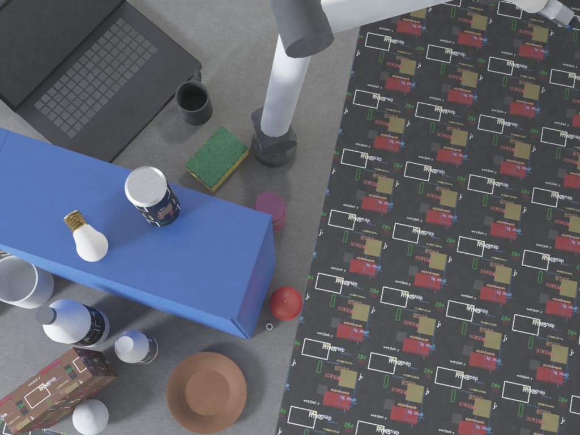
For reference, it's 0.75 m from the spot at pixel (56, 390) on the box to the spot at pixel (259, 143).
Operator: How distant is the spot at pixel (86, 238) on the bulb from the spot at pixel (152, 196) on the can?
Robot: 0.186 m.
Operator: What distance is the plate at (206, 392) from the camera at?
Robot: 1.957 m.
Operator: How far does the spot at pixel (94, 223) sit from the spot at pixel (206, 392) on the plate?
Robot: 0.702 m.
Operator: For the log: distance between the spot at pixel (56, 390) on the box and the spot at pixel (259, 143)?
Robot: 0.75 m.
